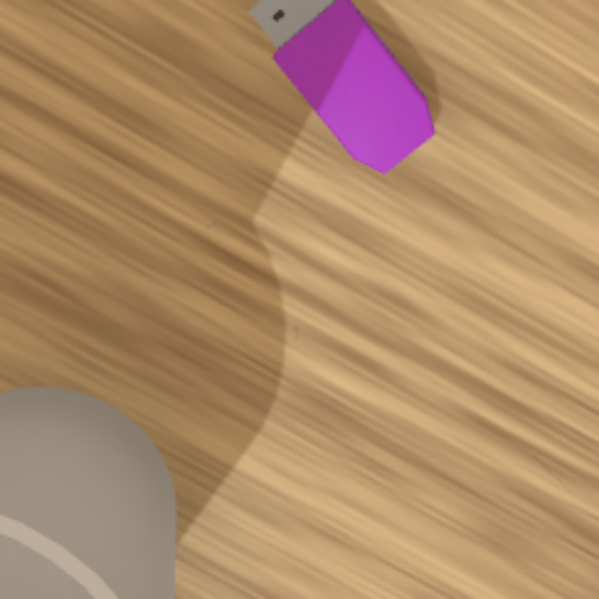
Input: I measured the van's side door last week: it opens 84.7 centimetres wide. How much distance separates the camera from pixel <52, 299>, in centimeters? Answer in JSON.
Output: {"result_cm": 25.9}
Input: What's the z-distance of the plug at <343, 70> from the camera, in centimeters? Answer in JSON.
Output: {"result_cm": 23.4}
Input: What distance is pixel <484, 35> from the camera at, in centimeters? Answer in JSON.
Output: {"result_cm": 23.8}
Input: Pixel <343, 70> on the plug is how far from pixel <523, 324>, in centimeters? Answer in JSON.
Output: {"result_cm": 6.4}
